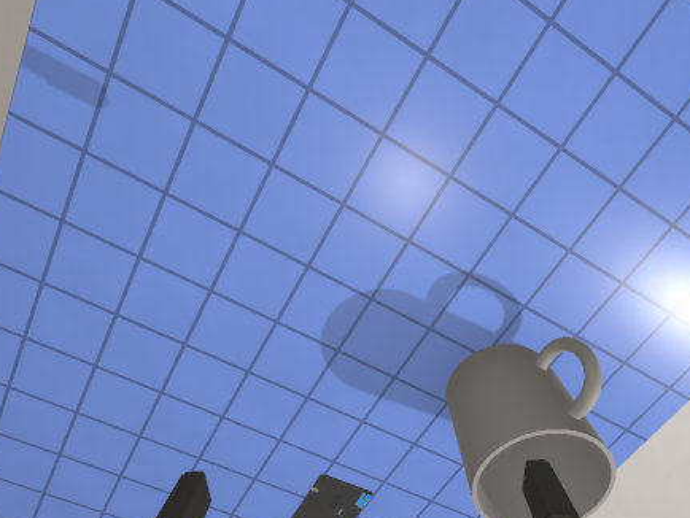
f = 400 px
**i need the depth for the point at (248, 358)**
0.318 metres

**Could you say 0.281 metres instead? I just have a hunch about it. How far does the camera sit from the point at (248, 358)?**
0.318 metres

